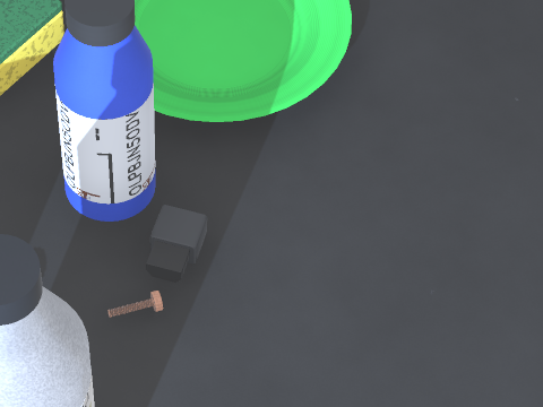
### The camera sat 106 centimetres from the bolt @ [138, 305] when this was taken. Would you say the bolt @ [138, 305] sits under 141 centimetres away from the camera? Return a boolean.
True

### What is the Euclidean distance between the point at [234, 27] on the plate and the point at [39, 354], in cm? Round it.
44 centimetres

